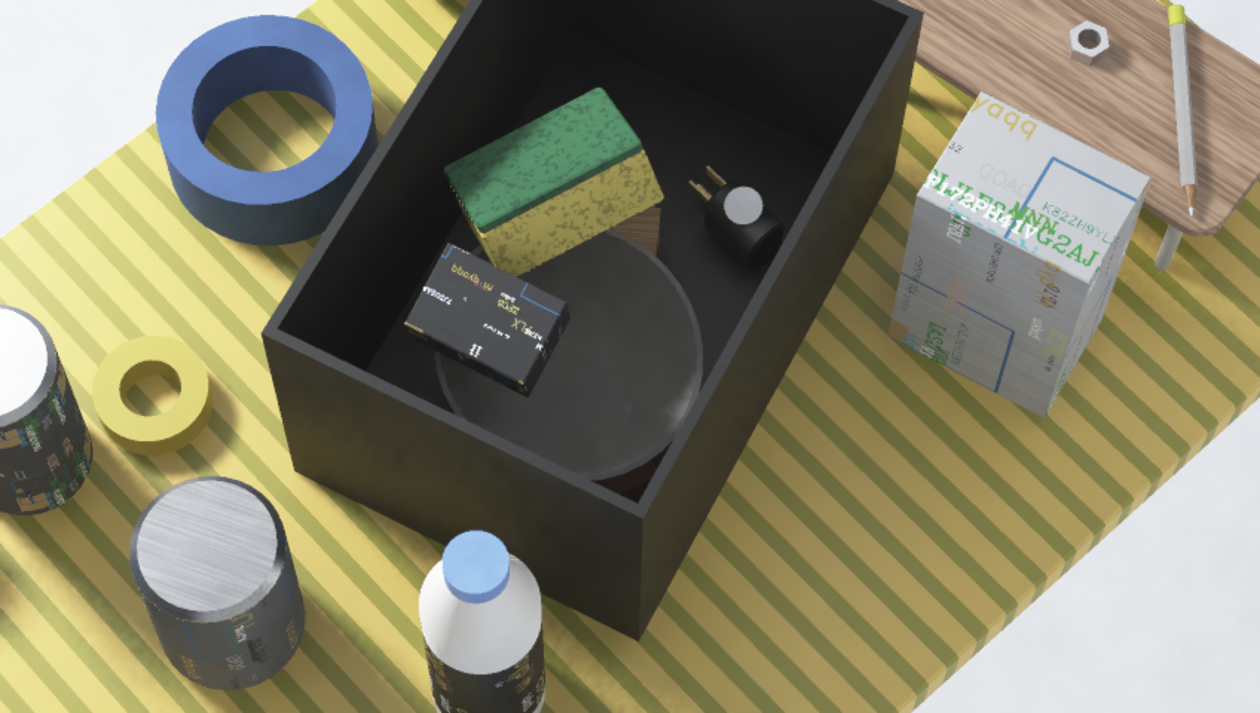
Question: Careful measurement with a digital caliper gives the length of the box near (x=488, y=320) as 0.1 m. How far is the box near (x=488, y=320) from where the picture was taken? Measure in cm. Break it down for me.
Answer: Real size = 10.0 cm (as stated)
Edge pixels: (423, 287), (552, 353)
Size in pixels = √((552 - 423)² + (353 - 287)²) = 145 px
Focal length ≈ 3040 px
Depth = focal length · real size / size in pixels = 3040 · 10.0 / 145 = 209.7 cm
